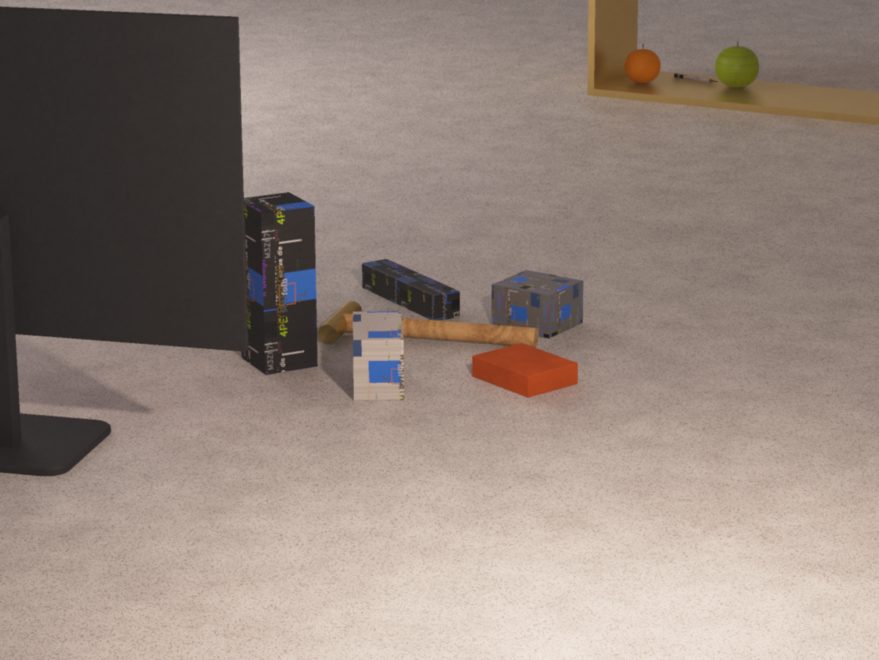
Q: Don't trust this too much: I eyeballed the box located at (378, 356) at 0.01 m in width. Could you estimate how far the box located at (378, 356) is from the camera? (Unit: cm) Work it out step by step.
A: Actual size ~ 6.0 cm
Endpoints: (353, 356), (403, 355)
Size in pixels = sqrt((403 - 353)**2 + (356 - 355)**2) = 50 px
Focal length ~ 2530 px
Distance from the camera = focal length * actual size / size in pixels = 2530 * 6.0 / 50 = 303.6 cm
